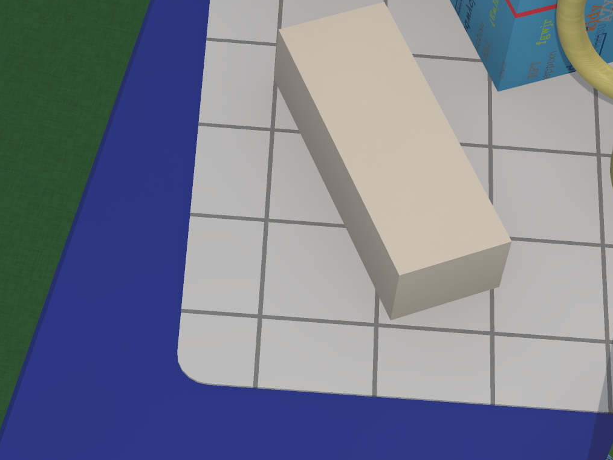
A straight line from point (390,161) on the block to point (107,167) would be 10.3 centimetres long.
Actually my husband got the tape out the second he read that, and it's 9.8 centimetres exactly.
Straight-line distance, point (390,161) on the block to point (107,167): 9.8 centimetres.
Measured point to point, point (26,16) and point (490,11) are 100.2 centimetres apart.
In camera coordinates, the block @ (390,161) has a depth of 65.6 centimetres.
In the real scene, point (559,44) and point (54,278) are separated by 19.3 centimetres, point to point.
